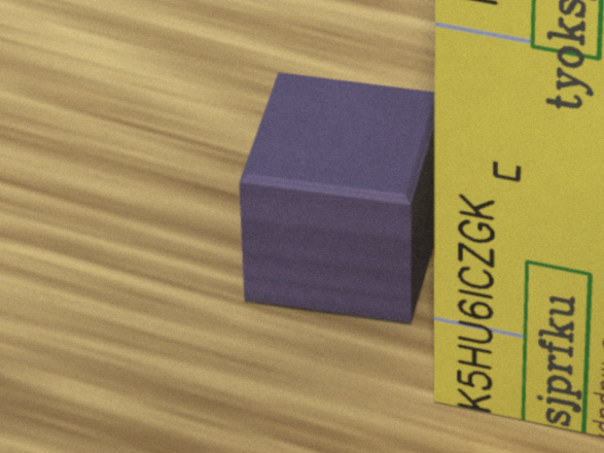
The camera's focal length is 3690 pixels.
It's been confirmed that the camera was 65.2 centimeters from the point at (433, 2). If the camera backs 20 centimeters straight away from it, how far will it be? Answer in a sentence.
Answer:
Going by the figure you gave, it's 85.2 centimeters.
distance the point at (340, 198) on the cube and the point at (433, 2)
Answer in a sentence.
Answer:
Going straight from the point at (340, 198) on the cube to the point at (433, 2) covers 8.7 centimeters.
